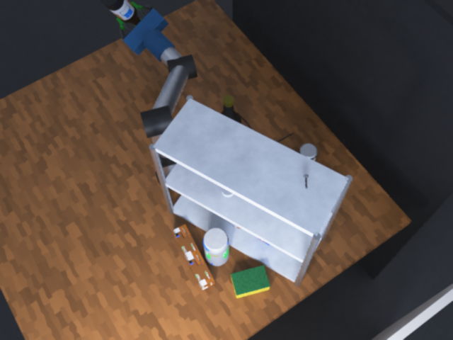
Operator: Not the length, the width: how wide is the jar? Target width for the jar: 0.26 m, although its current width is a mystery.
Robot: 0.07 m
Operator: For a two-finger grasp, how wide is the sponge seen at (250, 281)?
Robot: 0.1 m
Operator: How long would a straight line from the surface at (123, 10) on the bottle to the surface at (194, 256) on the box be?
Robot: 0.78 m
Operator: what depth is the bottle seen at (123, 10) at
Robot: 1.58 m
